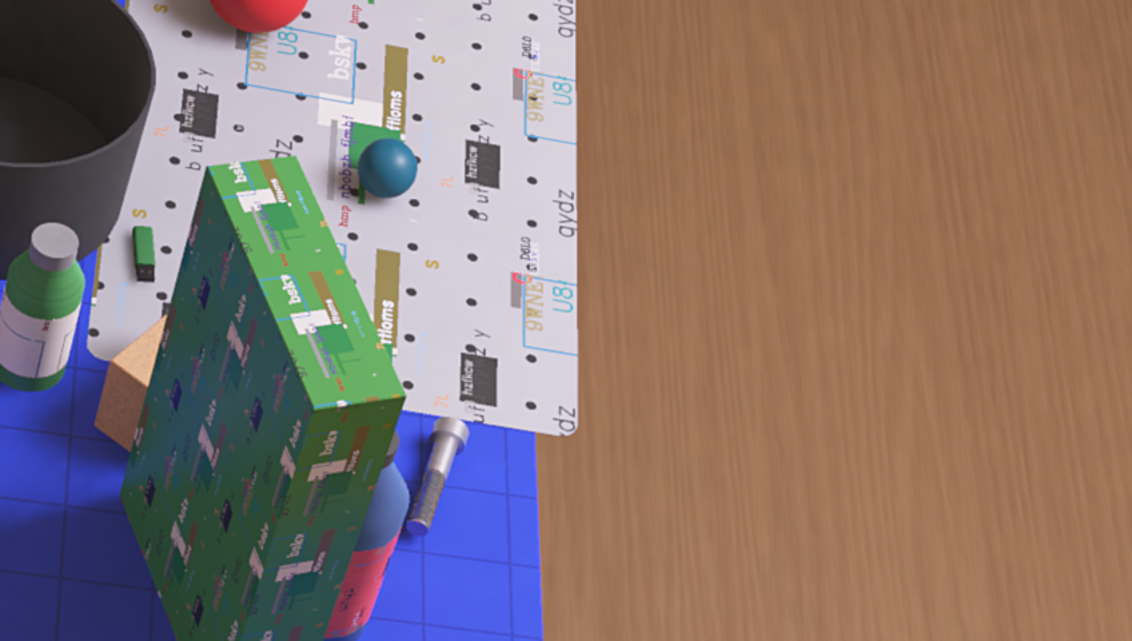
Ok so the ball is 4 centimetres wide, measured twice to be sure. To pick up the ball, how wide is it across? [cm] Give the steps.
Physical size = 4.0 cm (from the question)
So the width is 4.0 cm.
